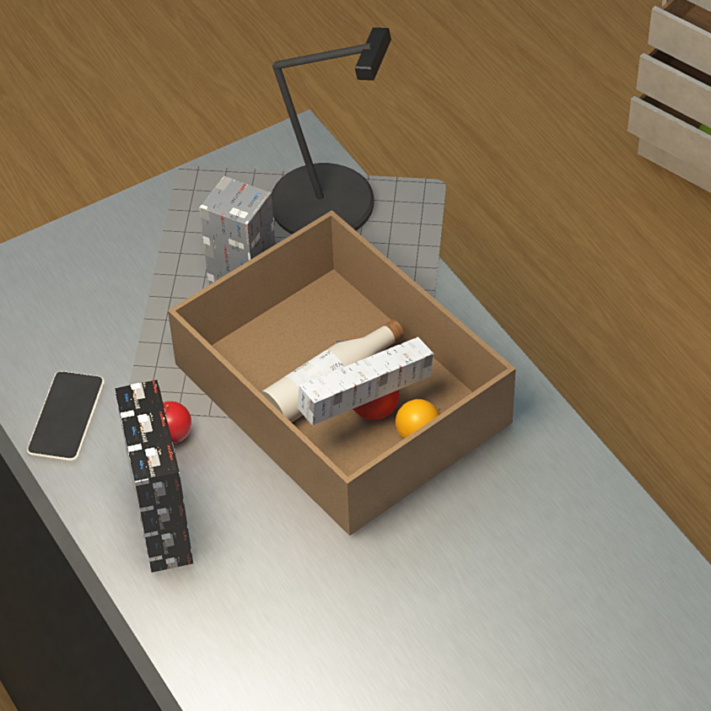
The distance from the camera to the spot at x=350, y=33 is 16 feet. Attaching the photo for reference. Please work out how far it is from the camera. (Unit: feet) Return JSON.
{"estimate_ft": 16}
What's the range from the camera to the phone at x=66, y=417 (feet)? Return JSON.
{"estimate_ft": 9.6}
